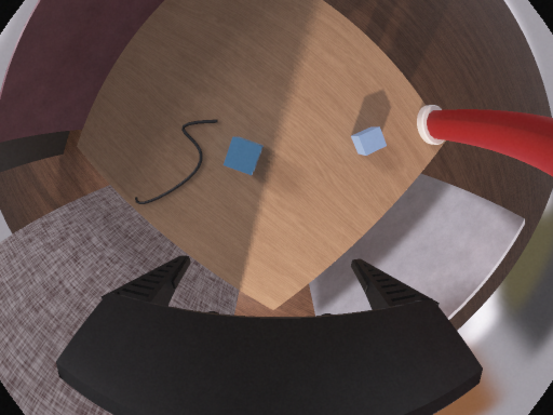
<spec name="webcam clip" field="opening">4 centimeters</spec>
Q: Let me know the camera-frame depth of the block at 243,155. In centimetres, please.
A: 31.7
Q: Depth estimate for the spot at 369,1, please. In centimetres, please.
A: 81.6
